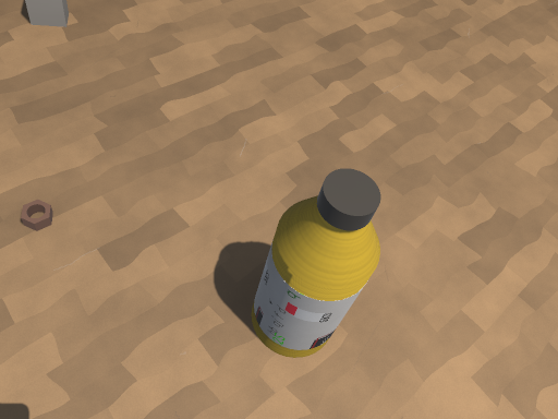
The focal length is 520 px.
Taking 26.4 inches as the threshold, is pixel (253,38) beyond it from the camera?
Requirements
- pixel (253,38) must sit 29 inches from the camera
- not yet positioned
No
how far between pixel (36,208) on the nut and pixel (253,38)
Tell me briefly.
About 11.7 inches, straight-line.
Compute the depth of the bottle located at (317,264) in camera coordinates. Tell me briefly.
I'd estimate 10.8 inches.
